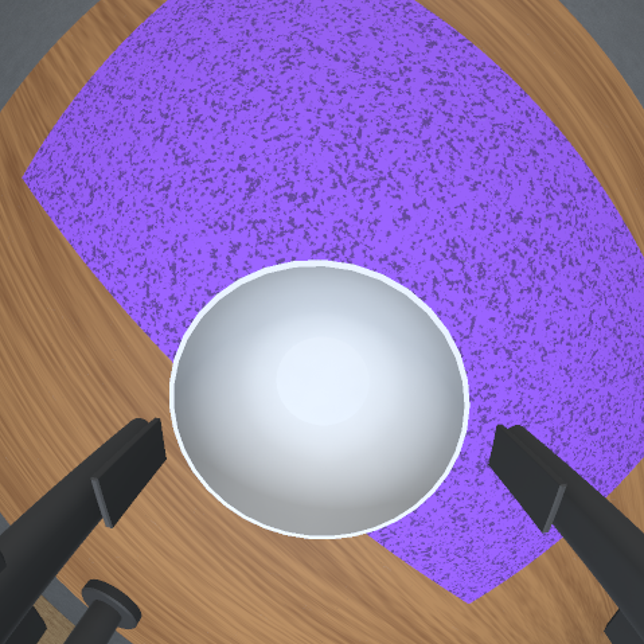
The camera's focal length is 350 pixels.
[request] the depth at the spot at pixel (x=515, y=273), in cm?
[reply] The camera is 22.6 centimeters from the spot at pixel (x=515, y=273).
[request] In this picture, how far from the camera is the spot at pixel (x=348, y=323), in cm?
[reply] It's 23 centimeters away.
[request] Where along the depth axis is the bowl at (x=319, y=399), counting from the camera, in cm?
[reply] Somewhere near 24.3 centimeters.
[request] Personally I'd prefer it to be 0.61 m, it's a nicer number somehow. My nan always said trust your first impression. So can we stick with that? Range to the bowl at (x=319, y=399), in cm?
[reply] Approximately 24.3 centimeters.
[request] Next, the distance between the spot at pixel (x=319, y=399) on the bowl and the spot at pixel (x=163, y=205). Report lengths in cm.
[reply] I'd say 18.4 centimeters.
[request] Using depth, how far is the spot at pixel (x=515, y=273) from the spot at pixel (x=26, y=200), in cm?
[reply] Close to 43.1 centimeters.
